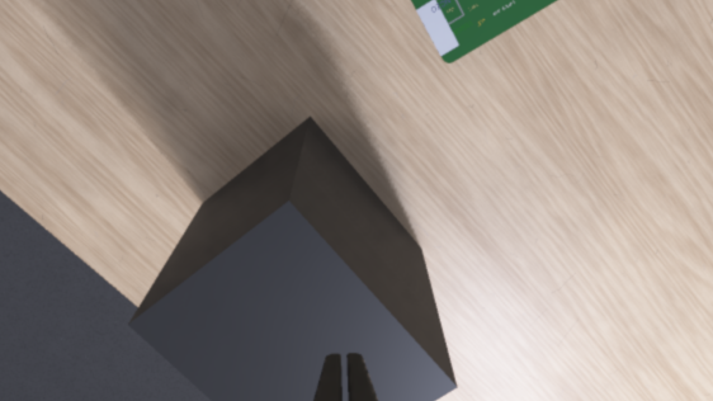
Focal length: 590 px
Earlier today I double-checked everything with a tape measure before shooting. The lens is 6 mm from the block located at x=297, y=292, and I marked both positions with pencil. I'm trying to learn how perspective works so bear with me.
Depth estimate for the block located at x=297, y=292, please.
I think there's been a mix-up: it looks like 172 mm, not 6 mm.

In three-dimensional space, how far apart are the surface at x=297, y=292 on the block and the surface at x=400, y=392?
48 mm.

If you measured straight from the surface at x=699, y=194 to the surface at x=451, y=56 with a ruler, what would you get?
130 mm.

